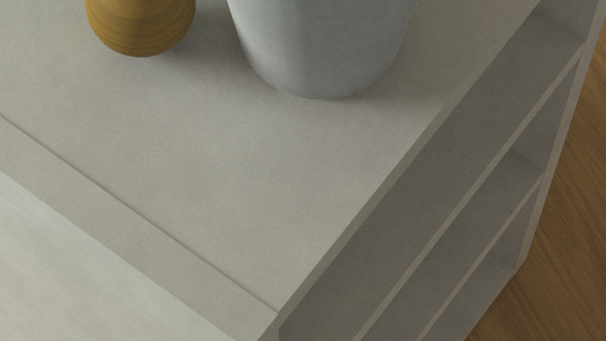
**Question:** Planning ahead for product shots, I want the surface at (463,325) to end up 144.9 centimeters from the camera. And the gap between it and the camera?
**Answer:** 104.6 centimeters

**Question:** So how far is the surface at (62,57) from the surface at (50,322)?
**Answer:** 17.8 centimeters

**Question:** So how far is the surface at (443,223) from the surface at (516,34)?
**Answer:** 10.2 centimeters

